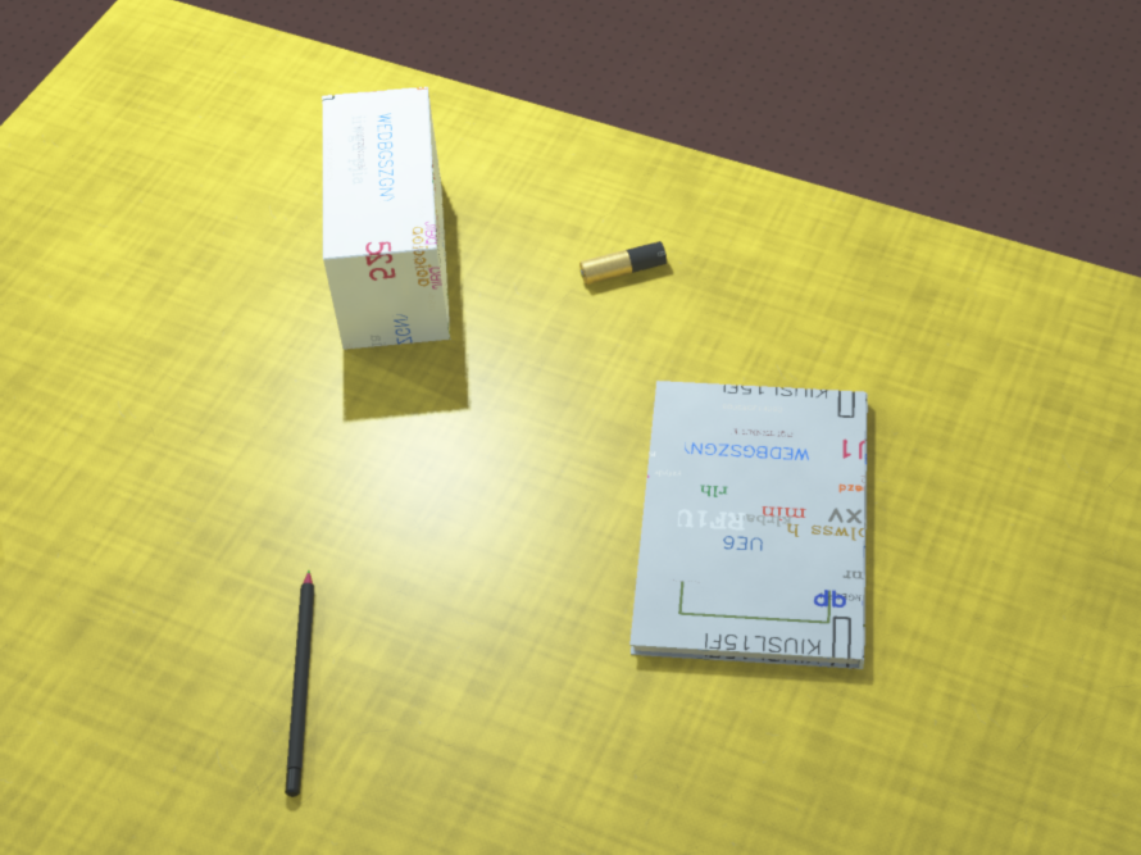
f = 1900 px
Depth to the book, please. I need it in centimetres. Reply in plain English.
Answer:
It's about 99.4 cm away.
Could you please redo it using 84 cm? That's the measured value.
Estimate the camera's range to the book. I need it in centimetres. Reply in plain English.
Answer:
84 cm.
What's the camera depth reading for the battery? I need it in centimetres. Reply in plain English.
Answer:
Depth: 93.9 cm.
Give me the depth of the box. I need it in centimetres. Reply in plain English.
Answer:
That's 88.4 cm.
